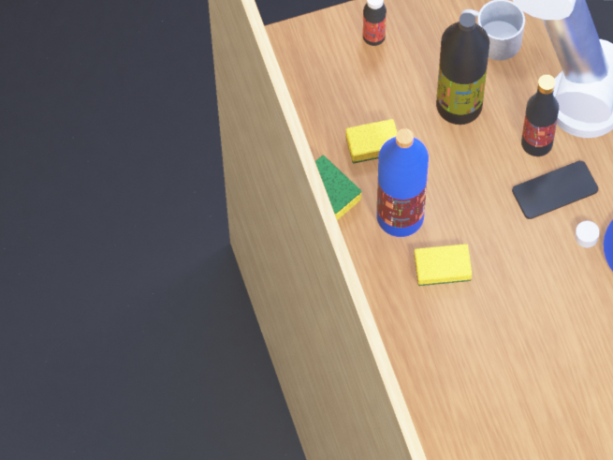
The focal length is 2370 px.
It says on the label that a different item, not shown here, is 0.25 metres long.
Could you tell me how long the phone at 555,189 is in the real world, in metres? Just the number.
0.15
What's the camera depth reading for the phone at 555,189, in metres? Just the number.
4.39
